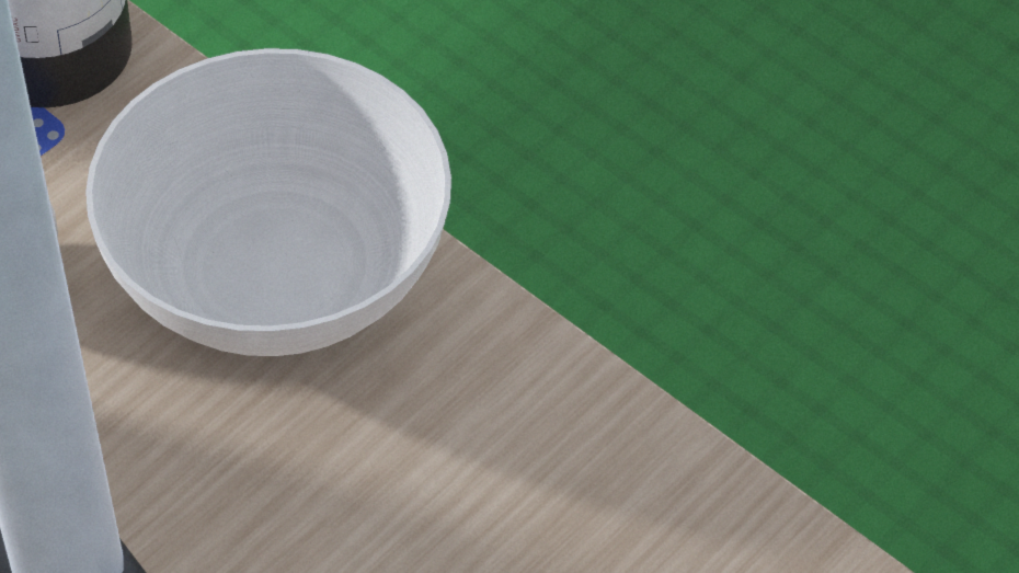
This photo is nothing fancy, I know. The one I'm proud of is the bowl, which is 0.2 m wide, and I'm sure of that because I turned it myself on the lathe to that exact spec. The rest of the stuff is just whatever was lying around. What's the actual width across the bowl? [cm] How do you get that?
Physical size = 20.0 cm (as stated)
Answer: 20.0 cm
